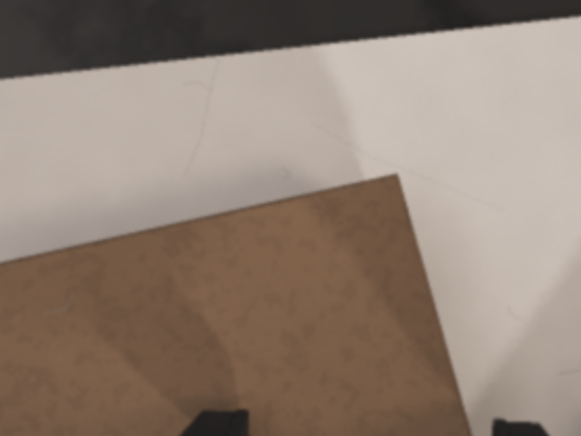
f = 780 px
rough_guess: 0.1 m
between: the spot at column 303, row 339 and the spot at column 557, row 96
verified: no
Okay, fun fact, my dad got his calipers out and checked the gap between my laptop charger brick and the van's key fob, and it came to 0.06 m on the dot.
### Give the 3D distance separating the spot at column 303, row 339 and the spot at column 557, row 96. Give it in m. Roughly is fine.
0.08

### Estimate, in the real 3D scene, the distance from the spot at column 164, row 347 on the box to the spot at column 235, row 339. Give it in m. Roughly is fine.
0.01

